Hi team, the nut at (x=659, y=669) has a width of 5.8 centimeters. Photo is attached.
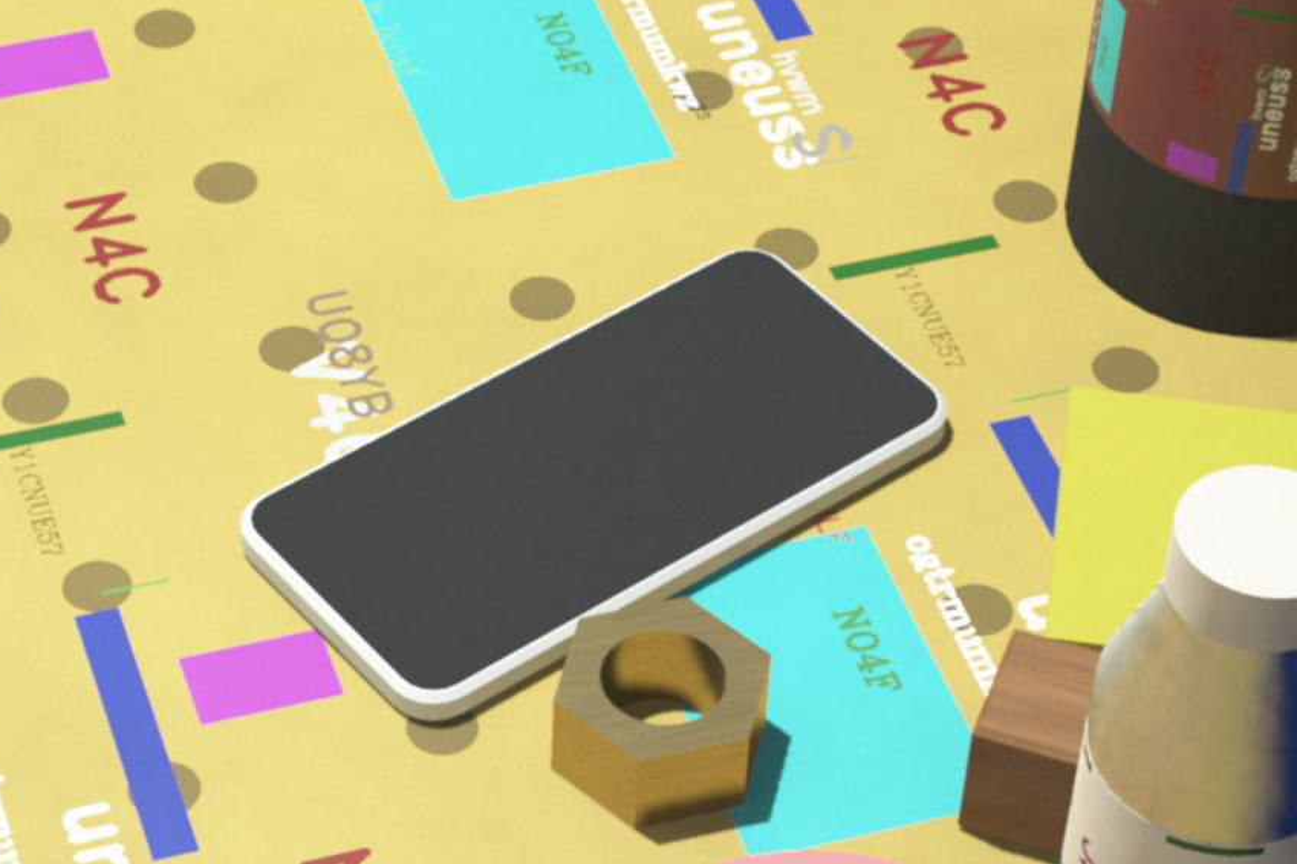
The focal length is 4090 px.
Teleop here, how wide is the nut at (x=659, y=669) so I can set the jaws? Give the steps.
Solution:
True span ≈ 5.8 cm, as given
So the width is 5.8 cm.
